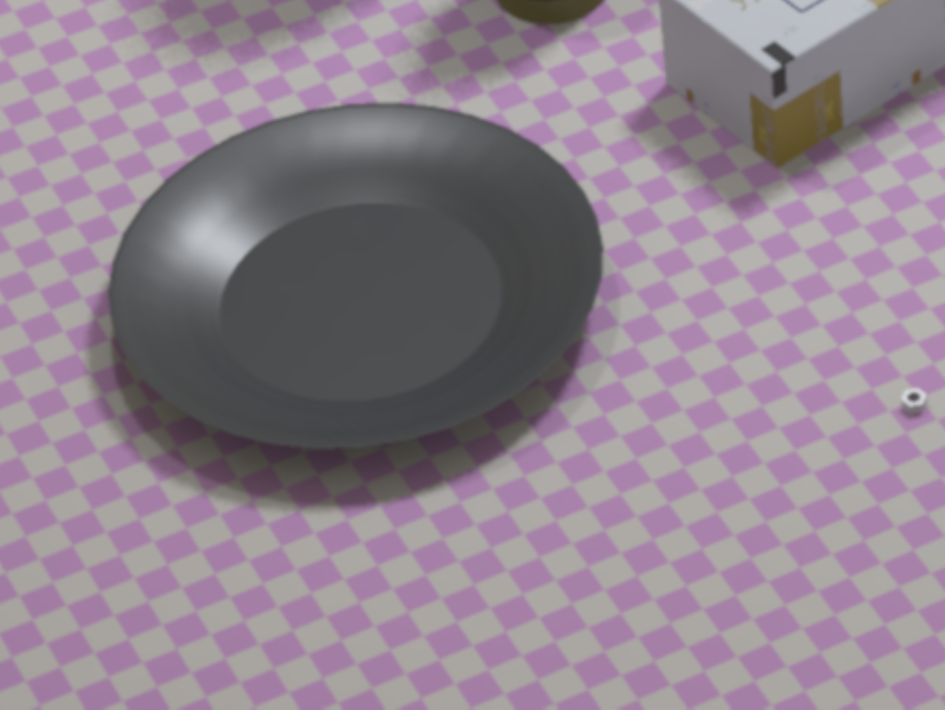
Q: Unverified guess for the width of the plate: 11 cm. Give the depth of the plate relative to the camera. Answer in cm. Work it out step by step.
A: True size ≈ 21.9 cm
Edge pixels: (110, 316), (601, 234)
Apparent size = √((601 − 110)² + (316 − 234)²) = 498 px
Focal length ≈ 5070 px
Depth = focal length × true size / apparent size = 5070 × 21.9 / 498 = 223.0 cm
